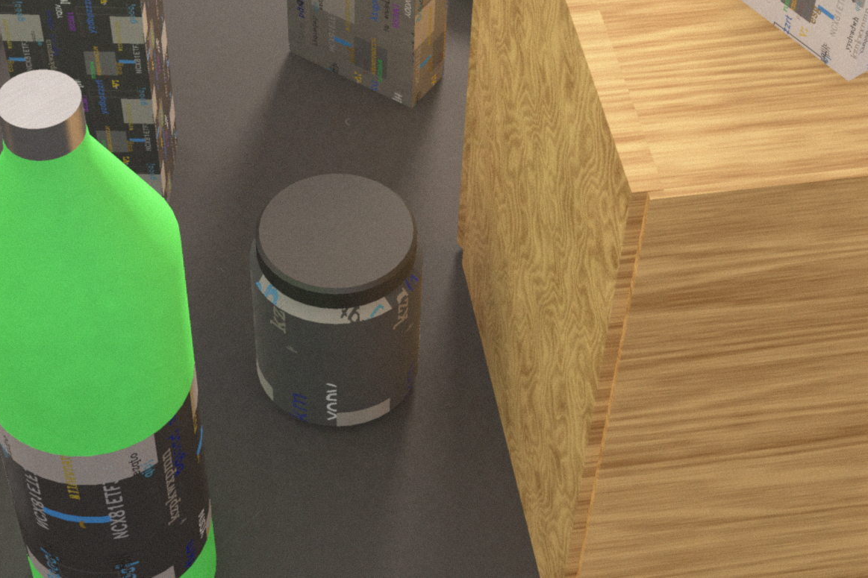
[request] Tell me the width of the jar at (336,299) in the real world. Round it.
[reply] 8 centimeters.
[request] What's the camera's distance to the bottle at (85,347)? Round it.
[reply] 66 centimeters.
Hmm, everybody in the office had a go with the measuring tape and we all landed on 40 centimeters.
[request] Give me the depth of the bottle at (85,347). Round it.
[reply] 40 centimeters.
